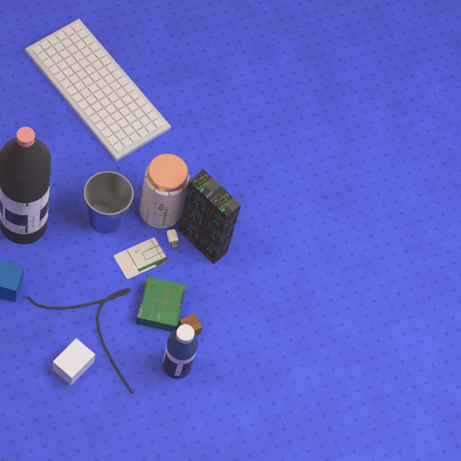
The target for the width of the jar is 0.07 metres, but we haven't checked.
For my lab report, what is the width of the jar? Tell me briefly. Close to 0.08 metres.
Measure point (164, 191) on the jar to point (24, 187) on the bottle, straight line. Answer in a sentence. It's about 0.26 metres.
